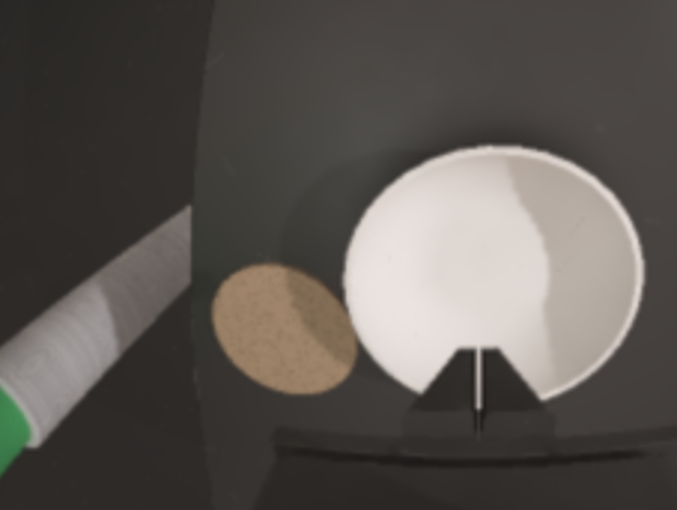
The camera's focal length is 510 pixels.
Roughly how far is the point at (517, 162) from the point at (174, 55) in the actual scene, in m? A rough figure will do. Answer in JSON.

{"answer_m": 1.09}

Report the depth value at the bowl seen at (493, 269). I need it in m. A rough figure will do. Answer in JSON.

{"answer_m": 0.25}

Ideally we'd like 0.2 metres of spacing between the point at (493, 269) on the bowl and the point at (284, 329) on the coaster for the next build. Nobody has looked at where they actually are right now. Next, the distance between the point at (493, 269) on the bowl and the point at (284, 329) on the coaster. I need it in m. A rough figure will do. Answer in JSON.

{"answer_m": 0.12}

